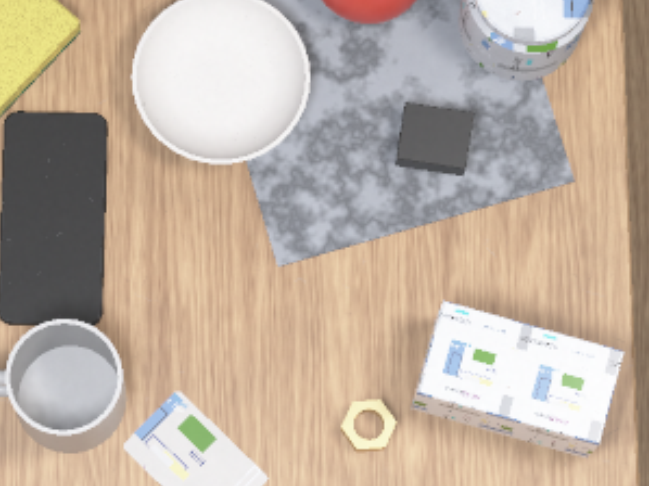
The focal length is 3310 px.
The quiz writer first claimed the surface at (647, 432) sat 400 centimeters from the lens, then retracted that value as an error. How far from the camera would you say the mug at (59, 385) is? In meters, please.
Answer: 2.21 meters.
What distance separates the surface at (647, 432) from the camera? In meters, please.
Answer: 3.11 meters.
